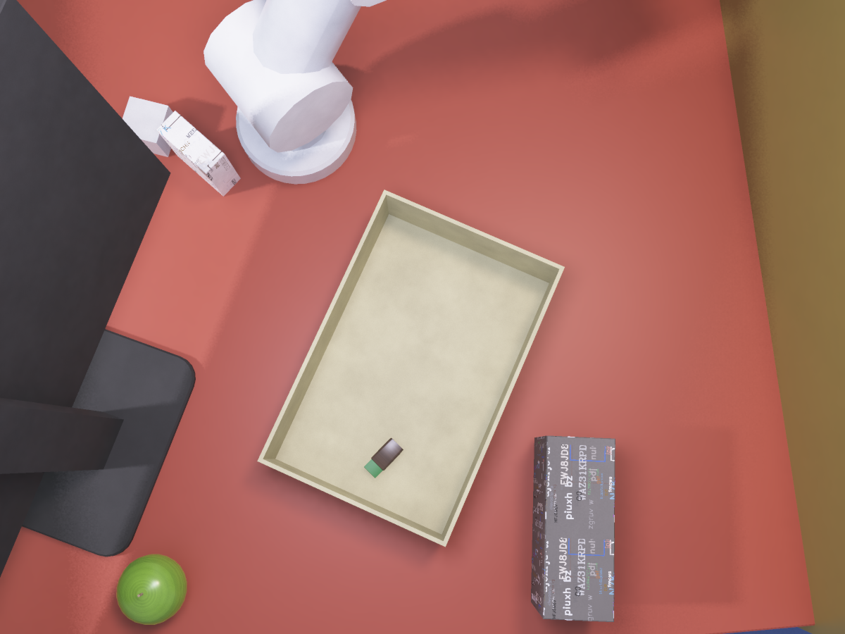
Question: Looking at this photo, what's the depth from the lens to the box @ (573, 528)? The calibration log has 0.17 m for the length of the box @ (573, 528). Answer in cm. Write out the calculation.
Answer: True span = 17.0 cm, as given
Edge pixels: (572, 620), (575, 437)
Span in pixels = sqrt((575 - 572)^2 + (620 - 437)^2) = 183 px
Focal length ≈ 860 px
Distance = focal length * true span / span in pixels = 860 * 17.0 / 183 = 79.9 cm
